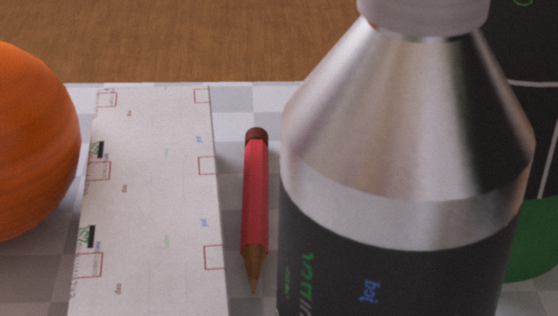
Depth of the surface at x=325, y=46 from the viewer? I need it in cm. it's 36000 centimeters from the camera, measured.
It looks closer to 187.8 centimeters, so I'd double-check that 36000 centimeters.
